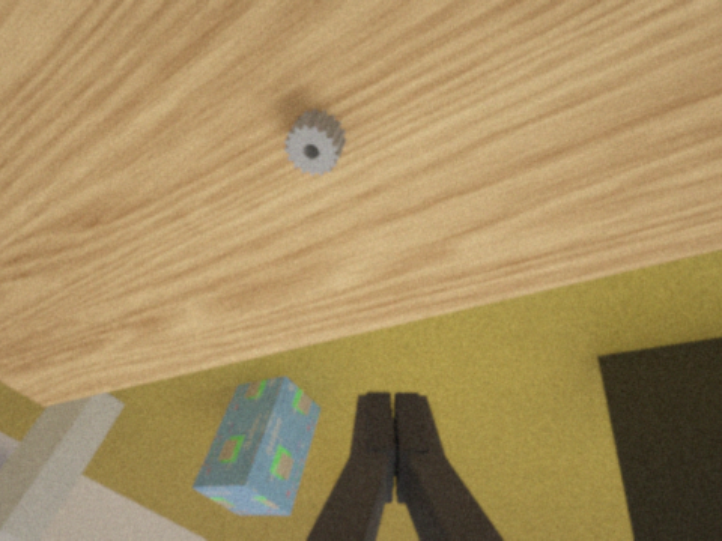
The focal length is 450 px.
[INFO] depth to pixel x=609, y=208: 25 centimetres.
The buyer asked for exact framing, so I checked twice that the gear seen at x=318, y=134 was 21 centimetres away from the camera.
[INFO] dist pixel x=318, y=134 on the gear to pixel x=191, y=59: 7 centimetres.
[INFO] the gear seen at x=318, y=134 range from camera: 21 centimetres.
